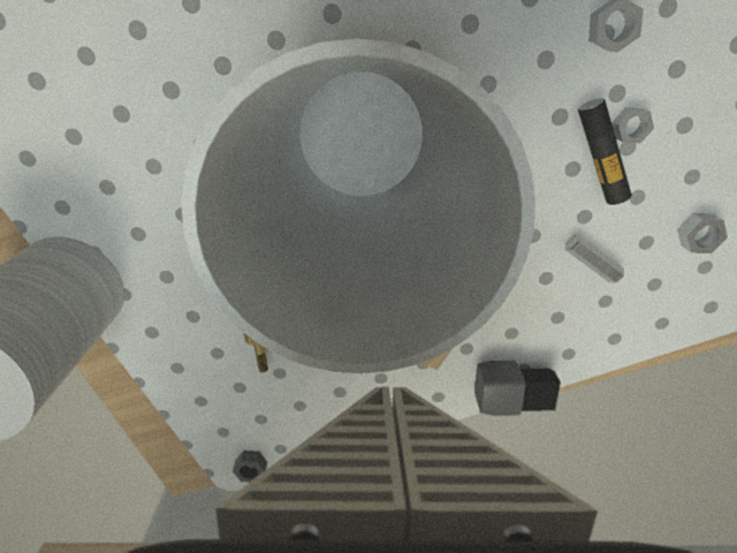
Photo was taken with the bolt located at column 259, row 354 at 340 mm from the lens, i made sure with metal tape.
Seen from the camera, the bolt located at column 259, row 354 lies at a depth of 340 mm.
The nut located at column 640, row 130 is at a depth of 284 mm.
